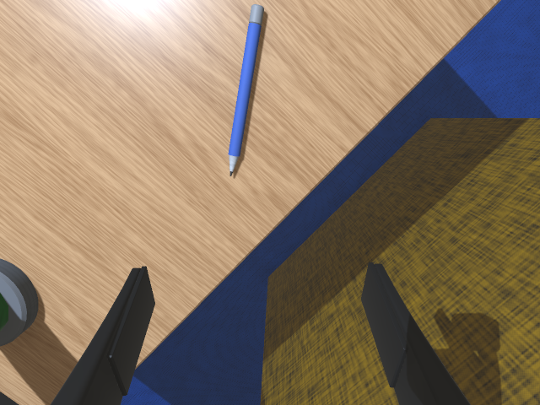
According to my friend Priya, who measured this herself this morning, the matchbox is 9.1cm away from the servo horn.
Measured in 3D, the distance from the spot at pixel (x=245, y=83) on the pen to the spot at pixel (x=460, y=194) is 56.8cm.
